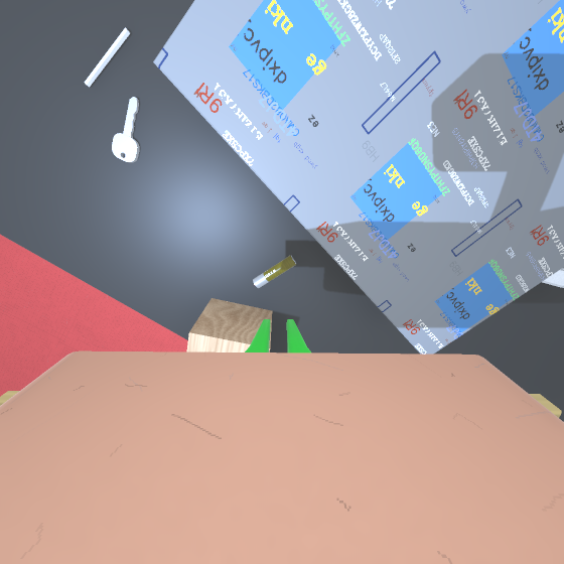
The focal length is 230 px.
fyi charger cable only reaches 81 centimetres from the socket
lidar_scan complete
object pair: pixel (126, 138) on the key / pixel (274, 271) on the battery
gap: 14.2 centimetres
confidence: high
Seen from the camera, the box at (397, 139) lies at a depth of 11.6 centimetres.
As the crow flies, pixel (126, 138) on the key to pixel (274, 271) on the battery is 14.2 centimetres.
